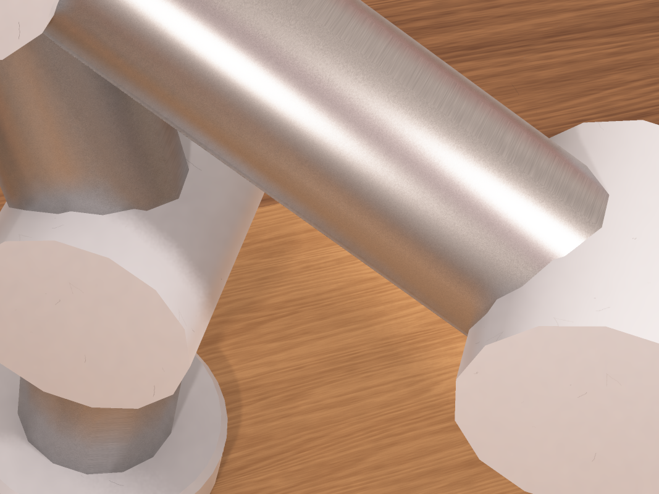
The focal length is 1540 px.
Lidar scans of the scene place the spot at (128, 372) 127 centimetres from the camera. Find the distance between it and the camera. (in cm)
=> 127
